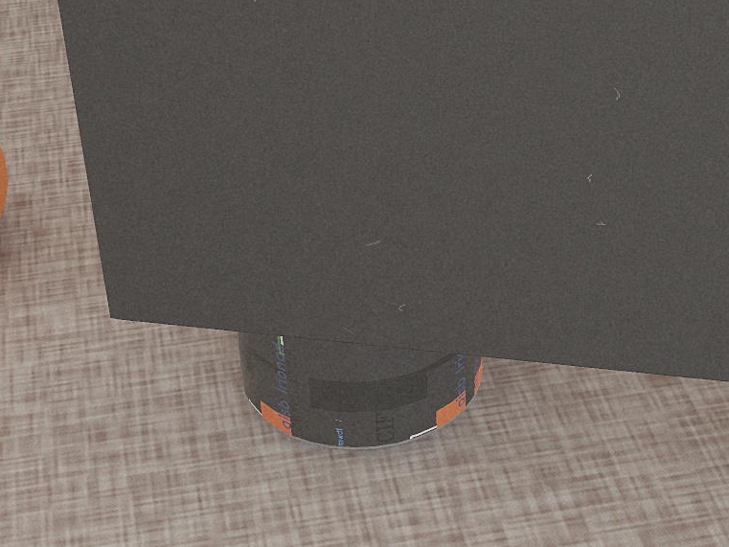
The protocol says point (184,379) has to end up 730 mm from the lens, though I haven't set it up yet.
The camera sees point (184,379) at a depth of 527 mm.
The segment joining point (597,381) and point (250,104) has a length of 245 mm.
